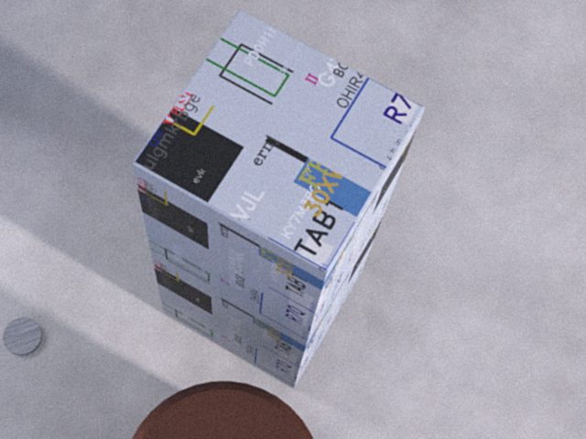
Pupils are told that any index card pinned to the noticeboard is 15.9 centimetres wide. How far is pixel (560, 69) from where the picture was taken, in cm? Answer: 58.5 centimetres from the camera.
